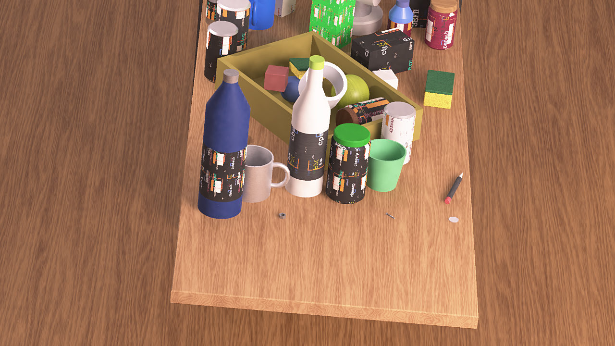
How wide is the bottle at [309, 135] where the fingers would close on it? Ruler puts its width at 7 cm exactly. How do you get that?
Real size = 7.0 cm (your figure)
Answer: 7.0 cm
